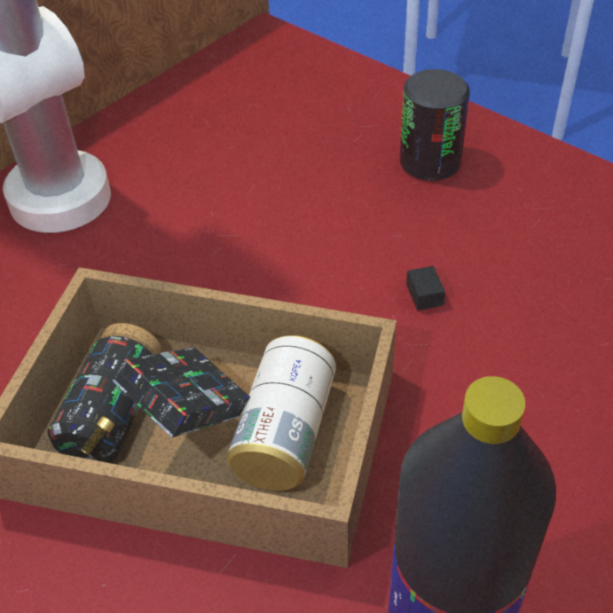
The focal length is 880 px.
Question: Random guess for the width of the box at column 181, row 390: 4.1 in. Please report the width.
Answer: roughly 3.2 in

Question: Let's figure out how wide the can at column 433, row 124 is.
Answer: About 2.8 in.

